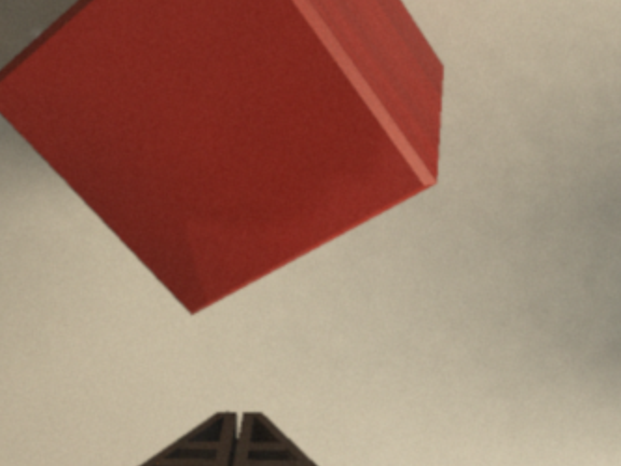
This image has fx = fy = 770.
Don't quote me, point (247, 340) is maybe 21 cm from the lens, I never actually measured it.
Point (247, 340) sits 19.7 cm from the camera.
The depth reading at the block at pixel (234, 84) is 10.6 cm.
